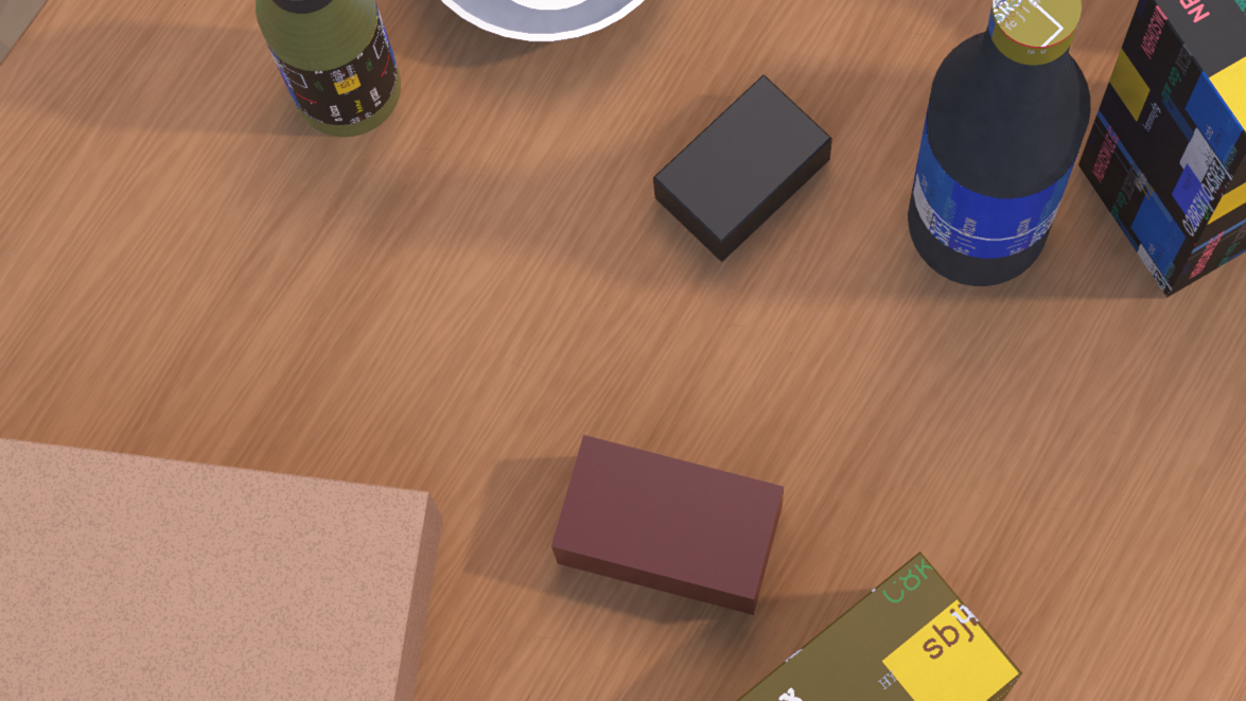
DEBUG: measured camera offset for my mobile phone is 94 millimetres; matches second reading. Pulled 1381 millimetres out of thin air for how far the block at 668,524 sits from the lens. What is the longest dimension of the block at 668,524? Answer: roughly 84 millimetres
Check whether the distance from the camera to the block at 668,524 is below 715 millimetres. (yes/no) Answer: no
